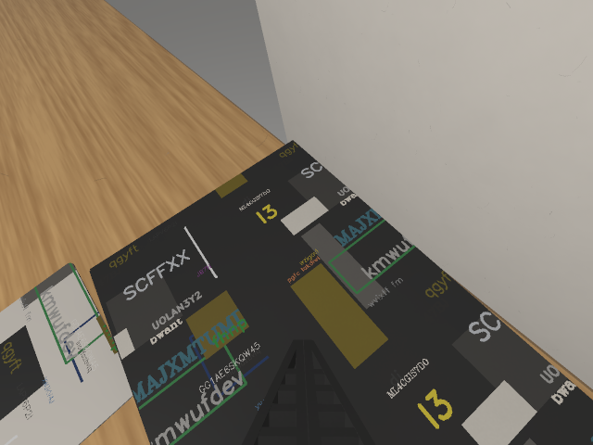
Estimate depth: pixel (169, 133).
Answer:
216 mm.
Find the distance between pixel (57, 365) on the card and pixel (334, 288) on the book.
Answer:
130 mm.
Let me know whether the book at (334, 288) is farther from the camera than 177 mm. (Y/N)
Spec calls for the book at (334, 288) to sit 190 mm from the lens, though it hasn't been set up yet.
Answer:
N.
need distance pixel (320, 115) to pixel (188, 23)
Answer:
1879 mm.
